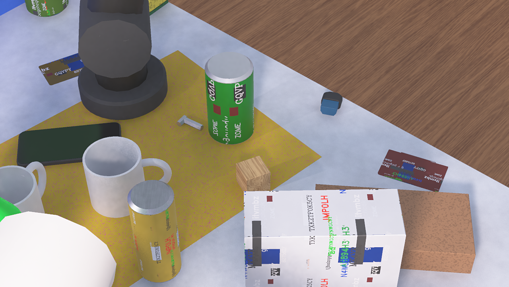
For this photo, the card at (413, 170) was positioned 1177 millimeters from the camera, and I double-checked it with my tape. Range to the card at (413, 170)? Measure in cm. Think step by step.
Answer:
Distance = 117.7 cm (given)
No estimate is needed, so the answer is 117.7 cm.
